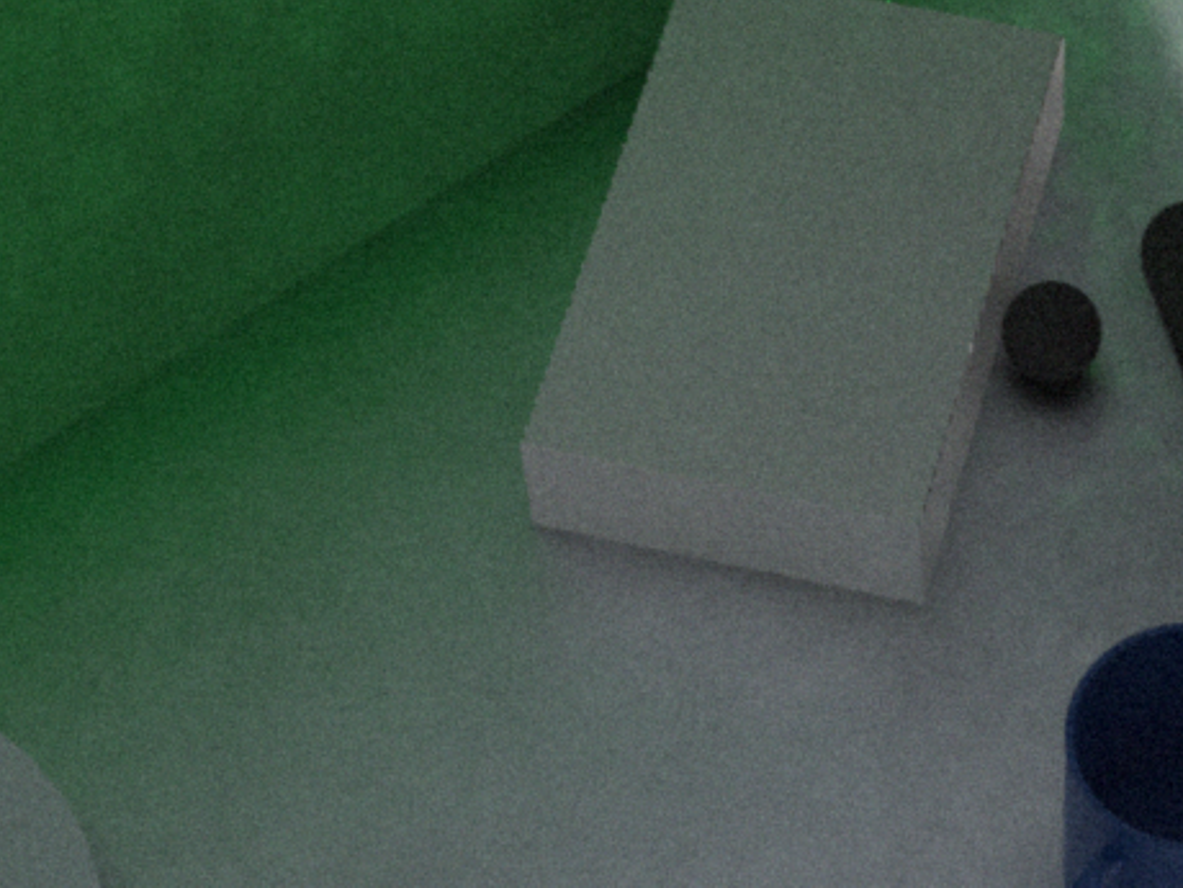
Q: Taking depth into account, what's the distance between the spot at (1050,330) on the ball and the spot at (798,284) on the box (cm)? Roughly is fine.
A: As the crow flies, the spot at (1050,330) on the ball to the spot at (798,284) on the box is 10 cm.
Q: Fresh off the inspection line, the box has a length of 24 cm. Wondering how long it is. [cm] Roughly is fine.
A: The overall length of the box works out to 24 cm.
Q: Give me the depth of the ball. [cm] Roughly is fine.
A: The z-distance from the camera to the ball is 196 cm.
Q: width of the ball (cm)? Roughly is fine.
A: The width of the ball is 4 cm.
